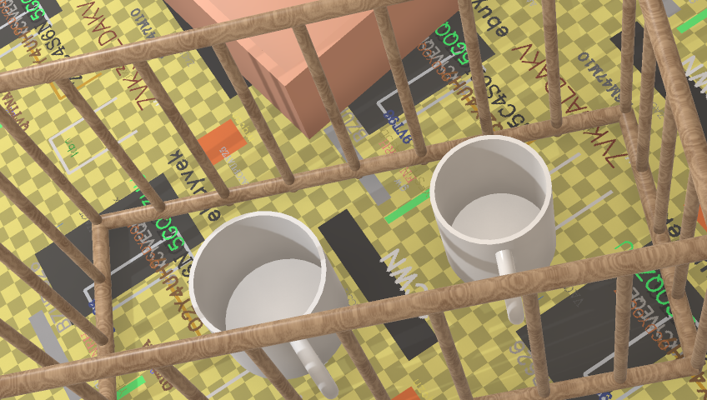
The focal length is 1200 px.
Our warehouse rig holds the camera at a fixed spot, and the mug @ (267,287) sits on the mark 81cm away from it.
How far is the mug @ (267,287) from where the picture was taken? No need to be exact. 81cm.
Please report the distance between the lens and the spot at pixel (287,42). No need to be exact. 89cm.
